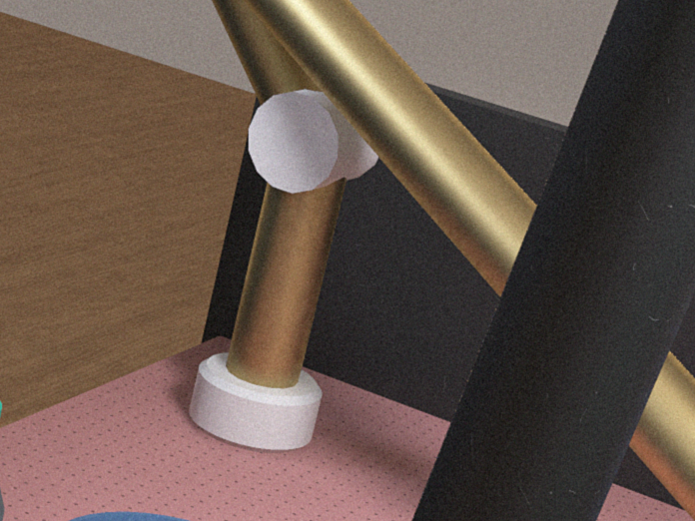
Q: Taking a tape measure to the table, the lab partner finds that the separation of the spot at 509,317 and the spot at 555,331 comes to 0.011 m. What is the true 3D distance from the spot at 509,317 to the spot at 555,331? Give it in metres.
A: 0.011
